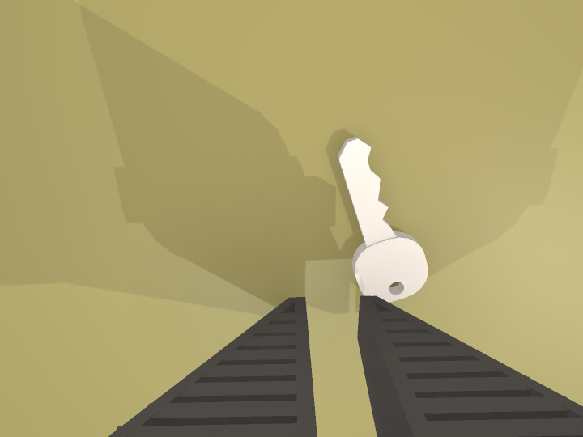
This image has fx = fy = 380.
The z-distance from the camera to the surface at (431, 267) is 0.1 m.
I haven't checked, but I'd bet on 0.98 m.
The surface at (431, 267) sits 0.1 m from the camera.
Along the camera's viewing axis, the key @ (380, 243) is 0.09 m out.
